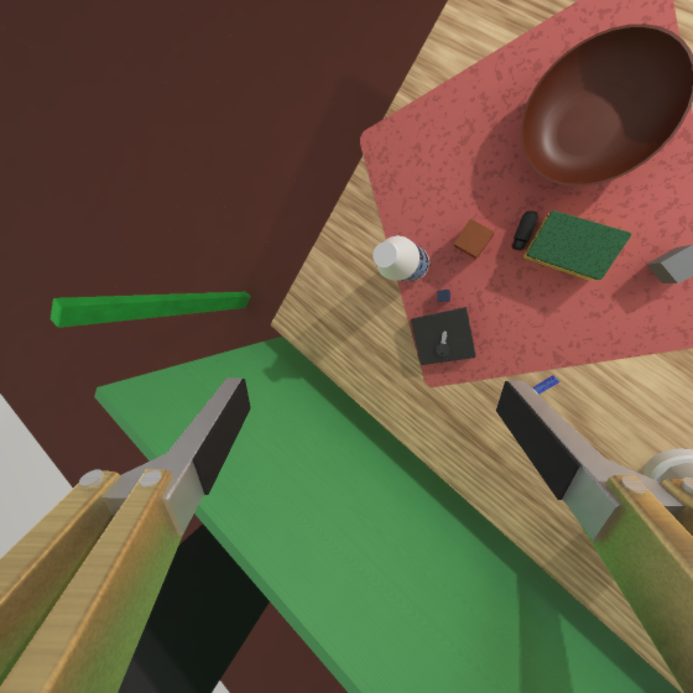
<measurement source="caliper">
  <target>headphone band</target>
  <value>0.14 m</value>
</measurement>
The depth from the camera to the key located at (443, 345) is 0.49 m.
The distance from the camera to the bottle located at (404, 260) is 0.37 m.
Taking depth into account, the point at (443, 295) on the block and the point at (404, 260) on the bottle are 0.15 m apart.
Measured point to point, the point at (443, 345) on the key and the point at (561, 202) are 0.27 m apart.
